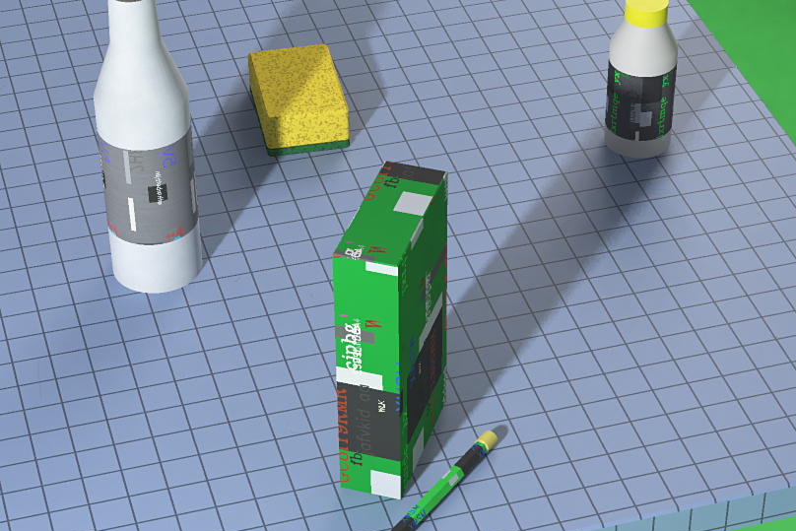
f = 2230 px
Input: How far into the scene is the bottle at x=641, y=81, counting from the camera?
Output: 5.1 ft
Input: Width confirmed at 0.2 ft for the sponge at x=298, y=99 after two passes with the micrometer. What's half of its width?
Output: 0.1 ft
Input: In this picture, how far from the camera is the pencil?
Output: 4.1 ft
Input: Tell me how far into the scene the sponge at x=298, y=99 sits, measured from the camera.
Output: 5 ft
